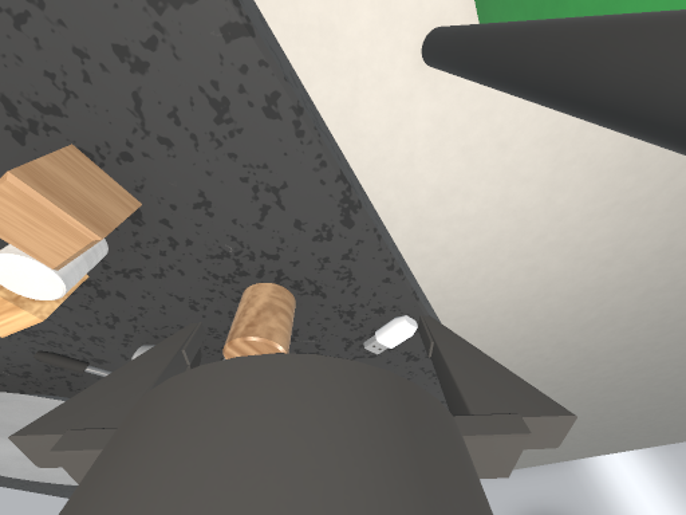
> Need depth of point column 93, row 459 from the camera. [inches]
2.6 inches.
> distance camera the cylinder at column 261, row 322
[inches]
5 inches.
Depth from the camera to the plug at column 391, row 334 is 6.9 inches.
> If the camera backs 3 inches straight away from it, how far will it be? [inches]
9.9 inches.
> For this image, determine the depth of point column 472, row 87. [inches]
34.4 inches.
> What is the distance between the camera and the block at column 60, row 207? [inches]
3.7 inches.
